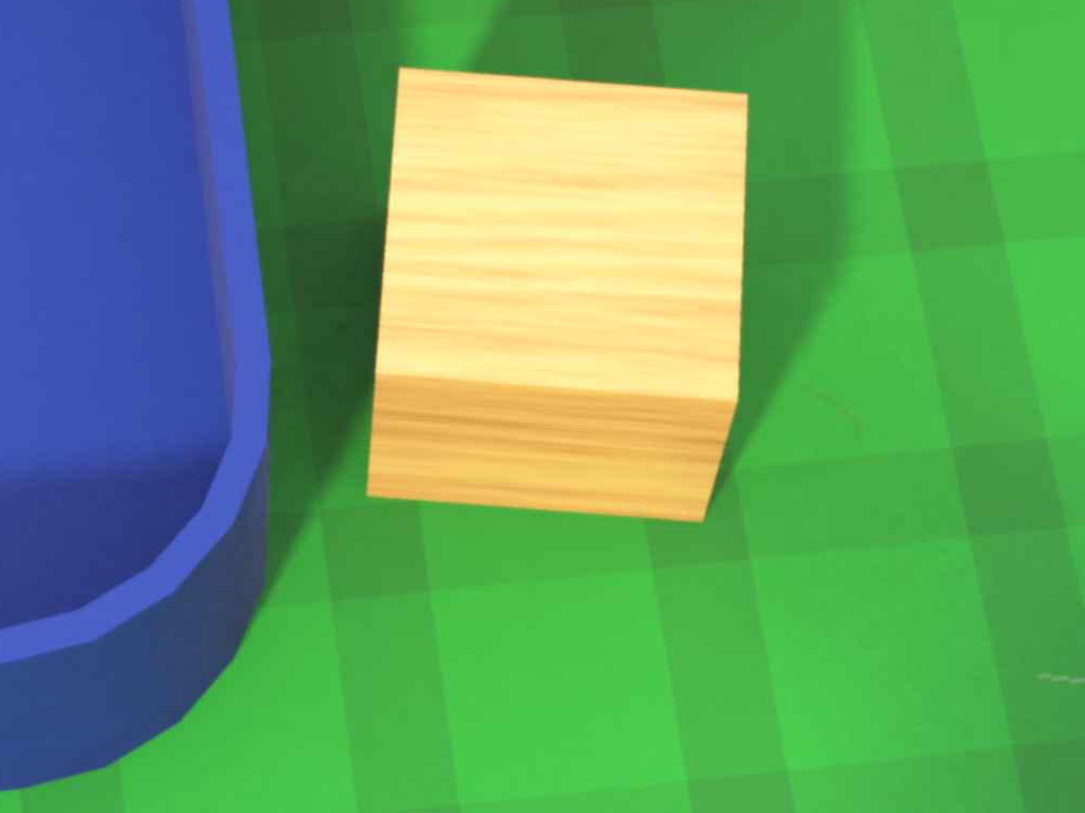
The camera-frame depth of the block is 0.48 m.
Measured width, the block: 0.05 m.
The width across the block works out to 0.05 m.
